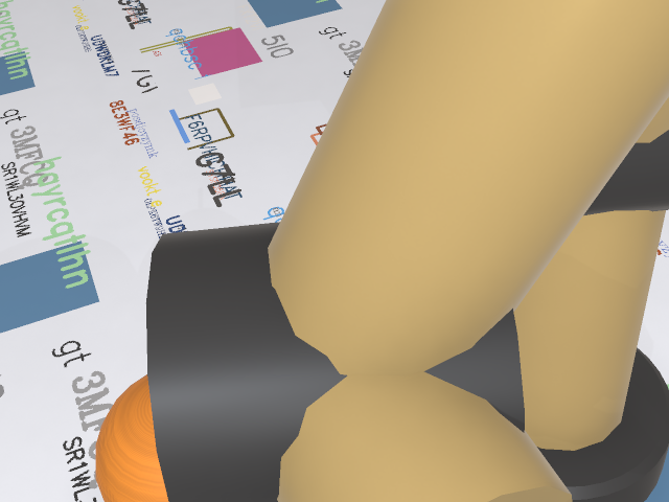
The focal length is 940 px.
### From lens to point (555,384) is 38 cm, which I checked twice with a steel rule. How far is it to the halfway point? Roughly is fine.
19 cm.

